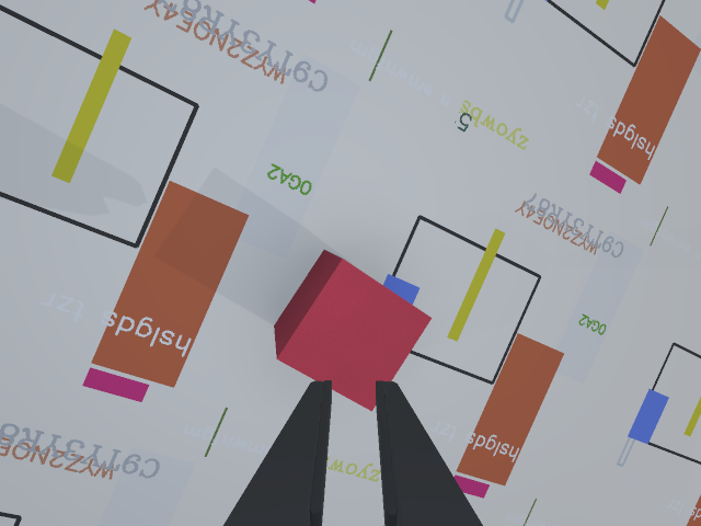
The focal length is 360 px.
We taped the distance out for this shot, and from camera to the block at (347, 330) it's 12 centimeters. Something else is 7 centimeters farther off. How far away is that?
19 centimeters
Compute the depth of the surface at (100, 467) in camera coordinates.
approximately 14 centimeters
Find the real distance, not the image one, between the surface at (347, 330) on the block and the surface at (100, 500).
approximately 13 centimeters
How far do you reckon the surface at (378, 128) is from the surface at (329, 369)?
approximately 10 centimeters
